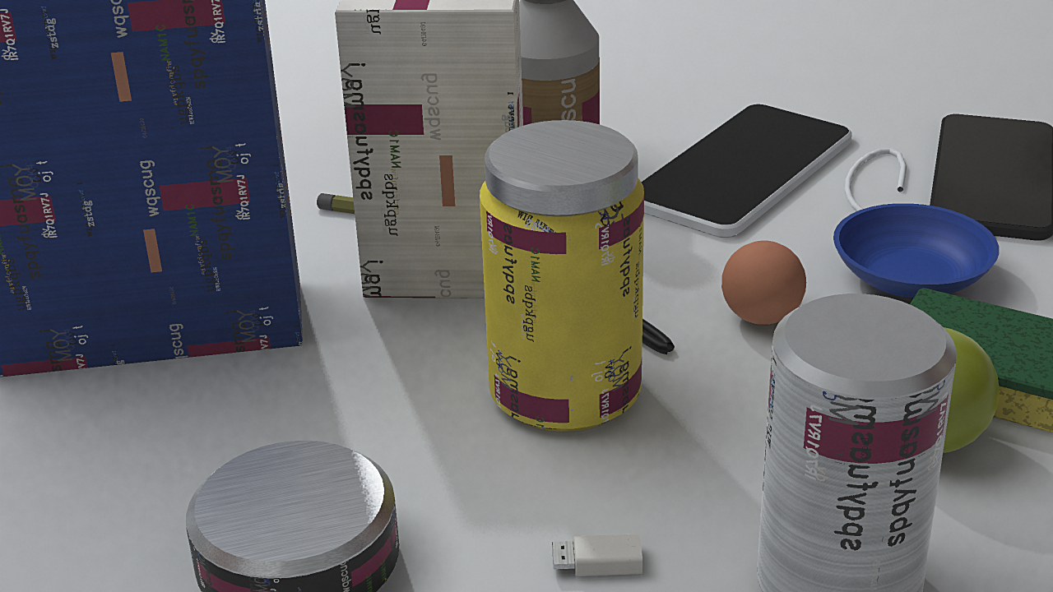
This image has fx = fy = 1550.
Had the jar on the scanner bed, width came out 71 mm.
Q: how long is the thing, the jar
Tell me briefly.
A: 142 mm.
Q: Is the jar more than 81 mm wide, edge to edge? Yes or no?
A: No
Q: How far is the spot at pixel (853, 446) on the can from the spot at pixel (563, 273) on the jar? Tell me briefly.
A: 167 mm
